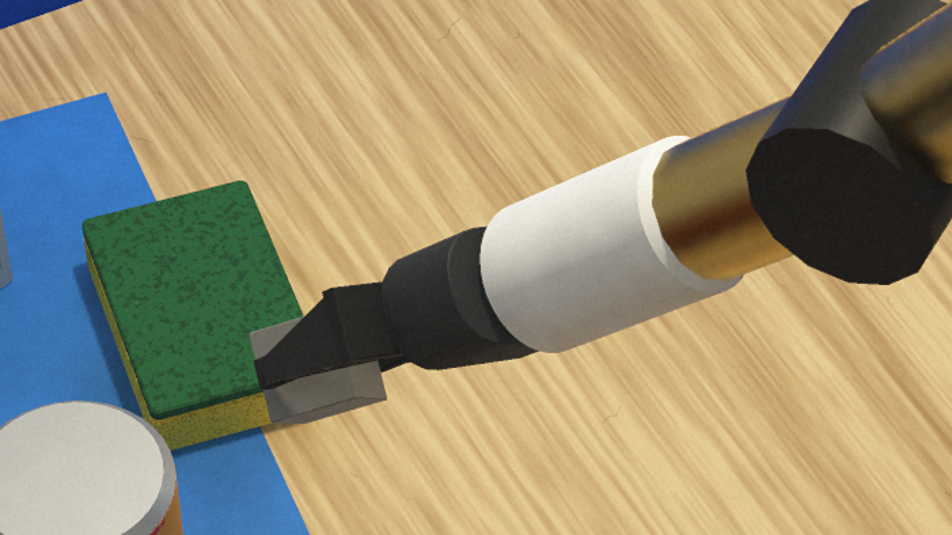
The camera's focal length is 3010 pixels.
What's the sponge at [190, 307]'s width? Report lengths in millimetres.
I'd estimate 74 millimetres.

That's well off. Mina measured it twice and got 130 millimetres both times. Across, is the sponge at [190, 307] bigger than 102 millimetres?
Yes.

